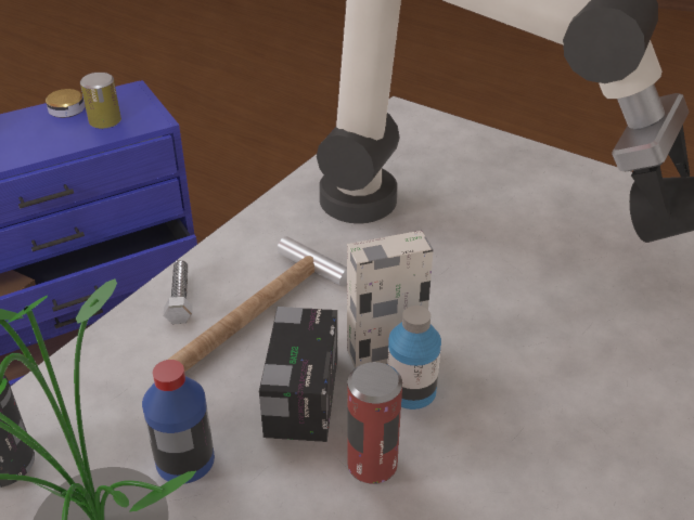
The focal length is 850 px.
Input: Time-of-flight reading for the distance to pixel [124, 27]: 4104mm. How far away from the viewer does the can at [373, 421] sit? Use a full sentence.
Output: The distance between the lens and the can at [373, 421] is 871mm.
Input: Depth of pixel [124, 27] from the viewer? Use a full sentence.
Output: The camera is separated from pixel [124, 27] by 4104mm.
